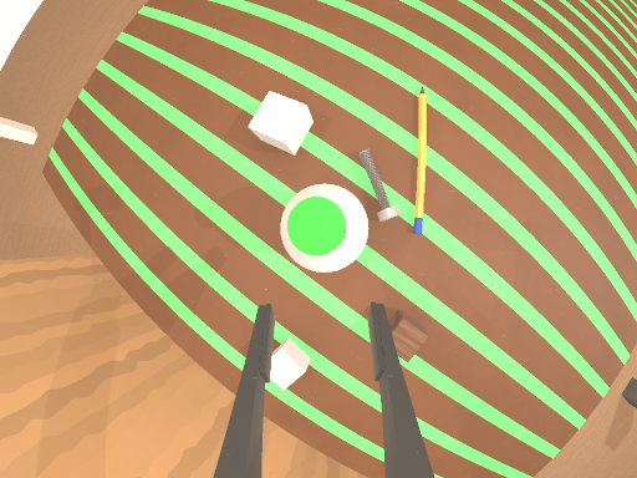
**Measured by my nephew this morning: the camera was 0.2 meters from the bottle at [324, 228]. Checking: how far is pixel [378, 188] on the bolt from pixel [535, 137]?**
0.26 meters

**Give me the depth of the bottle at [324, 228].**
It's 0.2 meters.

